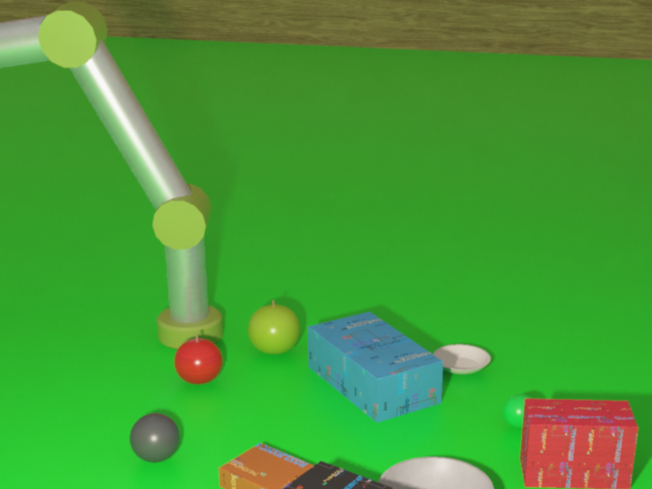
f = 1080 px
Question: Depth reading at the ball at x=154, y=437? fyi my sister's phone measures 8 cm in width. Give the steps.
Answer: Real span ~ 5.5 cm
Endpoints: (136, 455), (172, 420)
Span in the image = sqrt((172 - 136)**2 + (455 - 420)**2) = 50 px
Depth = focal length * real span / span in the image = 1080 * 5.5 / 50 = 118.8 cm
